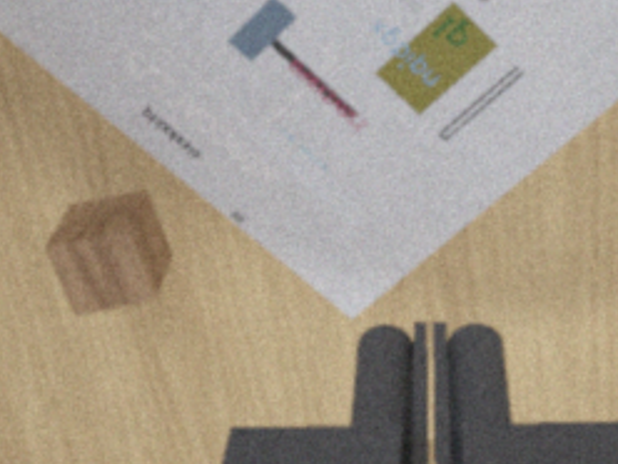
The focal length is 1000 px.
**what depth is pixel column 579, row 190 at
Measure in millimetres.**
381 mm.

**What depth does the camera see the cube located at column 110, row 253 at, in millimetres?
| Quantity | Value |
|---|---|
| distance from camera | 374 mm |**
374 mm.

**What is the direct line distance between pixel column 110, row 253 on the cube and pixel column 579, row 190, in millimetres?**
177 mm.

